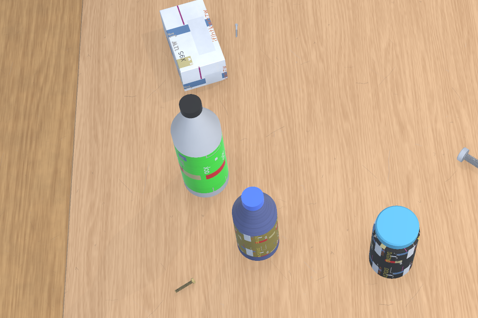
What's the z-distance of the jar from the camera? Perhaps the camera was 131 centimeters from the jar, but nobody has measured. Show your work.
Real span ≈ 6.2 cm
Edge pixels: (371, 236), (416, 247)
Span in pixels = sqrt((416 - 371)^2 + (247 - 236)^2) = 46 px
Focal length ≈ 950 px
Distance from the camera = focal length * real span / span in pixels = 950 * 6.2 / 46 = 128.0 cm
